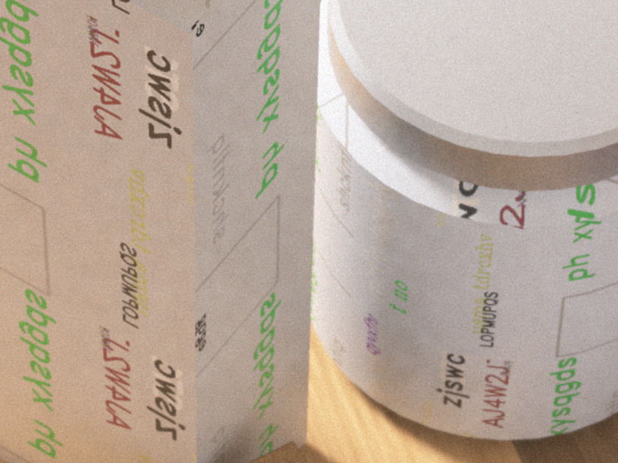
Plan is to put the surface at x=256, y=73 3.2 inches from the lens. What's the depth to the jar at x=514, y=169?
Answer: Around 29.8 inches.
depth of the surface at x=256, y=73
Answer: Around 27.7 inches.
